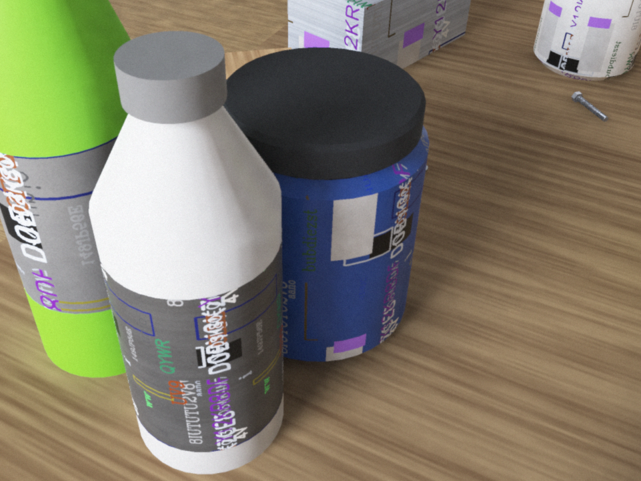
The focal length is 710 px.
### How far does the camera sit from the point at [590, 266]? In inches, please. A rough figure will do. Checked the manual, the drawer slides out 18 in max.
Approximately 15 in

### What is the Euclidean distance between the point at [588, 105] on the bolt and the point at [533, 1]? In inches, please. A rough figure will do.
Approximately 8 in

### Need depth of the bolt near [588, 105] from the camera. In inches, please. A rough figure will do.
Approximately 19 in

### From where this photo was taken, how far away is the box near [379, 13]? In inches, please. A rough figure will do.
Approximately 19 in

